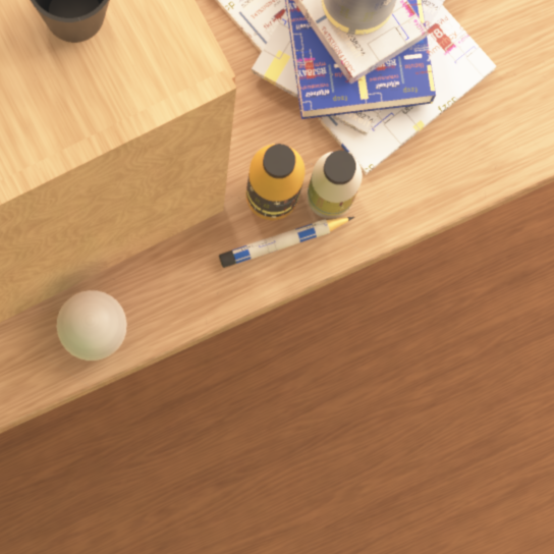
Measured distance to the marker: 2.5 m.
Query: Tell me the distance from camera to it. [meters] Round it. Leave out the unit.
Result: 2.5
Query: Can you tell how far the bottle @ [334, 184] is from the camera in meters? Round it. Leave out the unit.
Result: 2.4
